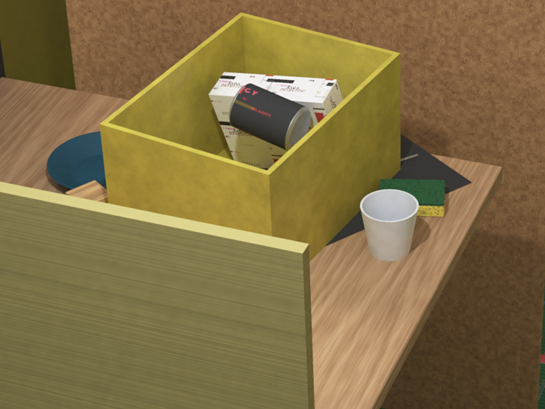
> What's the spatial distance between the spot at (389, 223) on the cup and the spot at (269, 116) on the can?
The distance from the spot at (389, 223) on the cup to the spot at (269, 116) on the can is 0.8 ft.
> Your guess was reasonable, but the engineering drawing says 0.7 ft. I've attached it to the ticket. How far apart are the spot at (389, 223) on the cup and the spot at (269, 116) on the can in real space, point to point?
The 3D distance between the spot at (389, 223) on the cup and the spot at (269, 116) on the can comes to 0.7 ft.
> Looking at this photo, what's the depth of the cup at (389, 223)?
Measured from the camera, the cup at (389, 223) is 7.6 ft away.
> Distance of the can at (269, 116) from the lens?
The can at (269, 116) has a depth from the camera of 7.8 ft.
